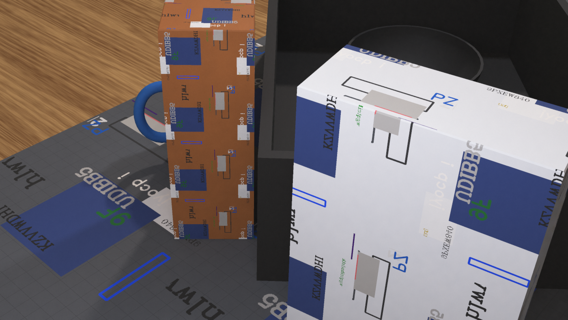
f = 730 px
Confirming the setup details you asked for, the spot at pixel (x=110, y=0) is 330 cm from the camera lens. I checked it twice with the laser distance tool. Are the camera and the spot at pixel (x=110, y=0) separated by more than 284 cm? yes
